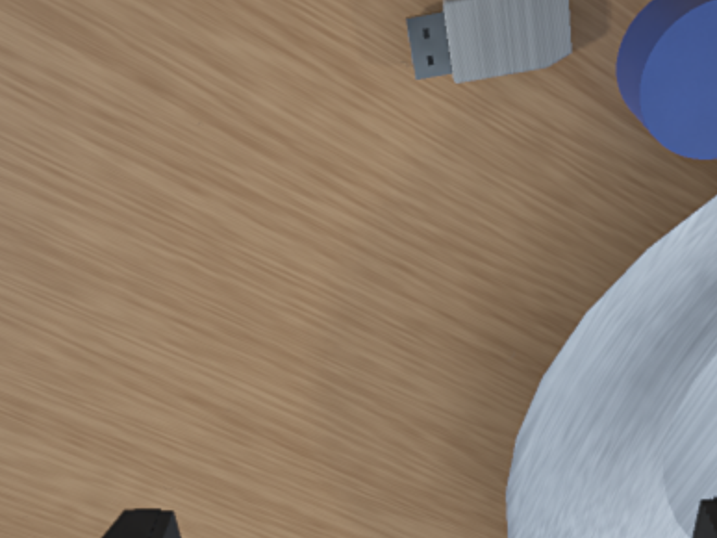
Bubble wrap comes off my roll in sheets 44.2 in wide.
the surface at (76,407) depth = 9.3 in
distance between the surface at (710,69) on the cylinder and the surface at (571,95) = 1.4 in
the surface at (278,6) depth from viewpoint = 6.7 in
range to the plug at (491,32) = 6.4 in
